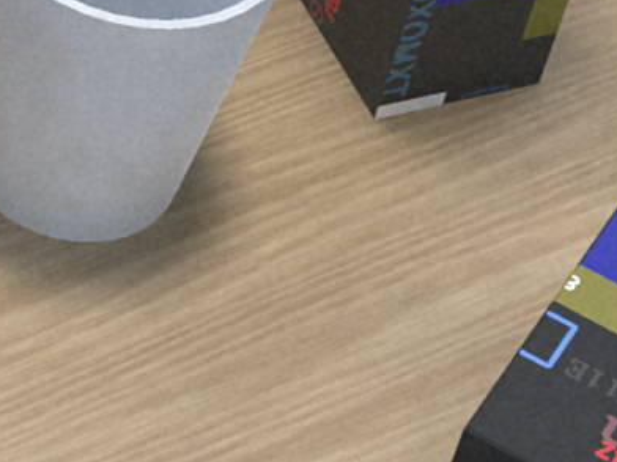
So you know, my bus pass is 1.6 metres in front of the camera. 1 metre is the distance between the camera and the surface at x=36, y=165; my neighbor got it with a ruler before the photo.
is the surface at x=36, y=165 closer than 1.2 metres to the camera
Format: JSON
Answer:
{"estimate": true}
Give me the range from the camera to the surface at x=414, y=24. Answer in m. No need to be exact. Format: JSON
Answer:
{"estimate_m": 1}
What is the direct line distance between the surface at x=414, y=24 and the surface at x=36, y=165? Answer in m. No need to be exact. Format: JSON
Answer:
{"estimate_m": 0.1}
